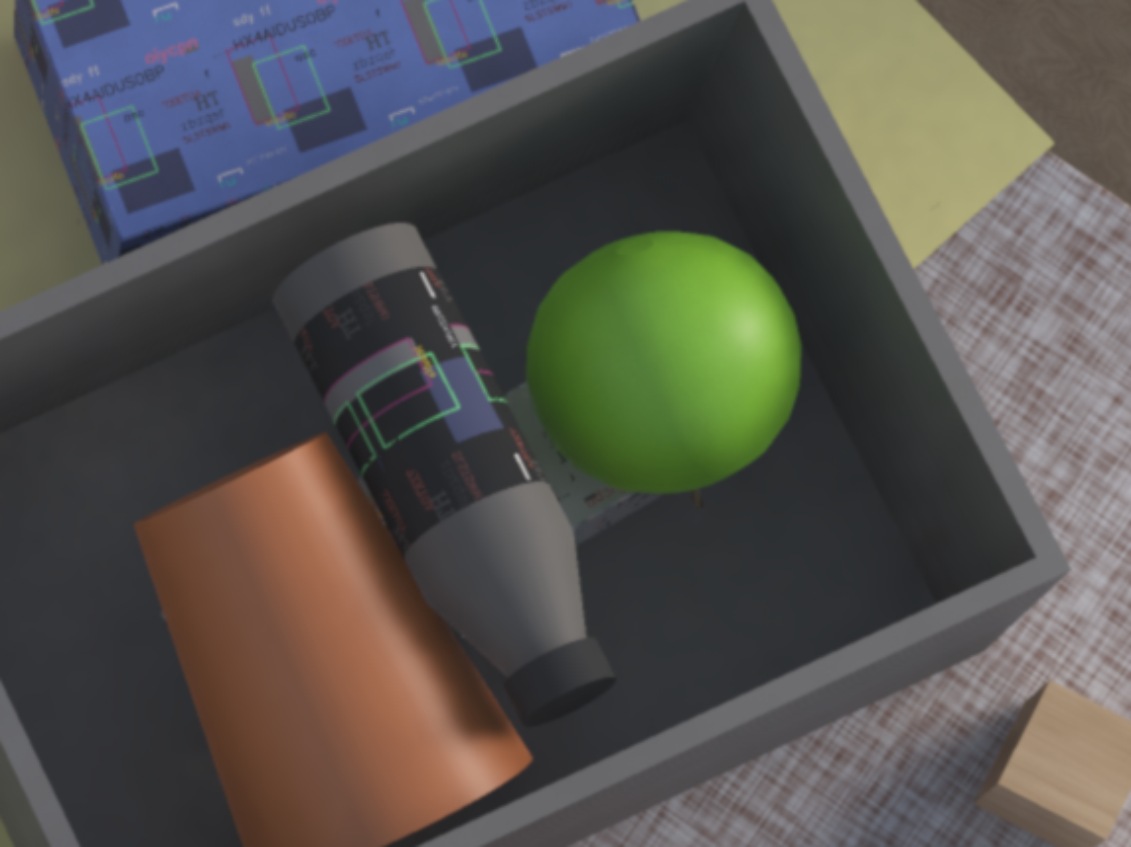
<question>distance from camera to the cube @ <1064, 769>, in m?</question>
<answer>1.47 m</answer>
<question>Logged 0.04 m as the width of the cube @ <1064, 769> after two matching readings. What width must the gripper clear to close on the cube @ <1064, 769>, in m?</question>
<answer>0.04 m</answer>
